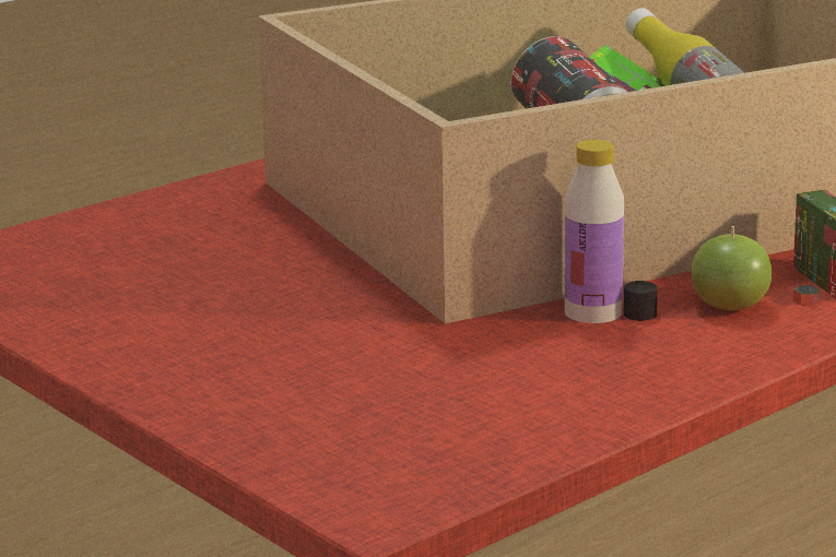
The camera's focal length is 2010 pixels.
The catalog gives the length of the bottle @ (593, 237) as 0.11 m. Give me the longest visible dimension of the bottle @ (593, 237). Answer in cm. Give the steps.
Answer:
Real size ~ 11.0 cm (from the question)
There's nothing to calculate: the length is 11.0 cm.
